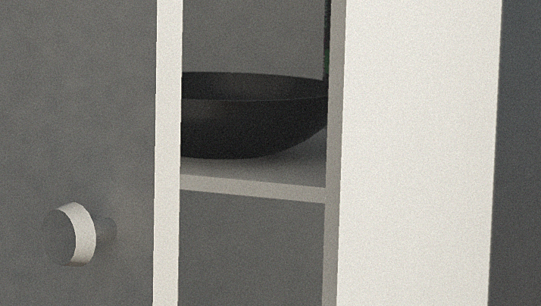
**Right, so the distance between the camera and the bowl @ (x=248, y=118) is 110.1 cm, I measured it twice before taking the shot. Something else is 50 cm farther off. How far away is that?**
160.1 cm

